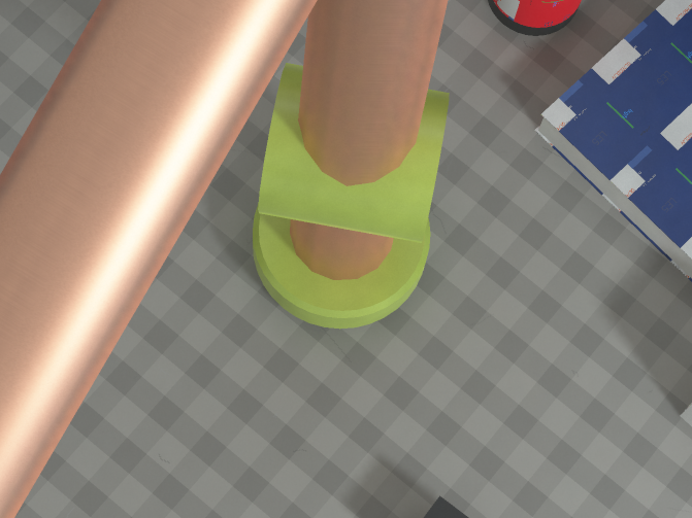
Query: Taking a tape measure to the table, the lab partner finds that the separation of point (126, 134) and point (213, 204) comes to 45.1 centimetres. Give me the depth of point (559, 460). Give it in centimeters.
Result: around 91.5 centimetres
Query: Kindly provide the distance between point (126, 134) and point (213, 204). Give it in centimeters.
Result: 45.1 centimetres
